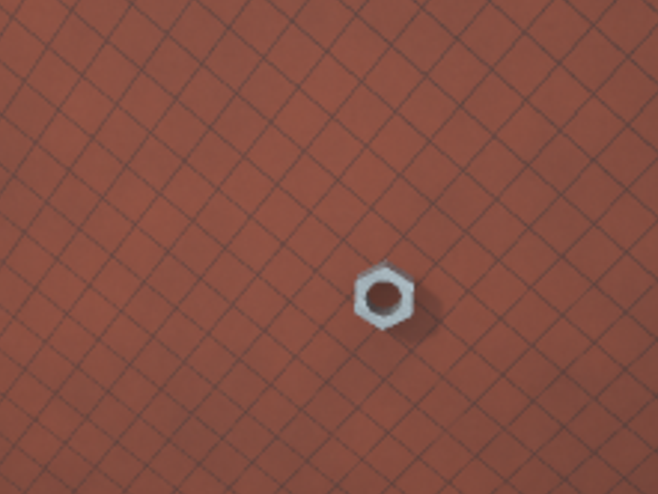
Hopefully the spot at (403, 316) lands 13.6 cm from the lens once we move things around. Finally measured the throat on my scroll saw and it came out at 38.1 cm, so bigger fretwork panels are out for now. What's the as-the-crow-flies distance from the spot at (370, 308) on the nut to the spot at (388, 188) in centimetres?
3.4 cm.
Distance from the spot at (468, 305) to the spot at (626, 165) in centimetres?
5.7 cm.
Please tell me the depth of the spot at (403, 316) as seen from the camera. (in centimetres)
22.6 cm.
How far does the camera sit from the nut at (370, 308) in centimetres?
22.9 cm.
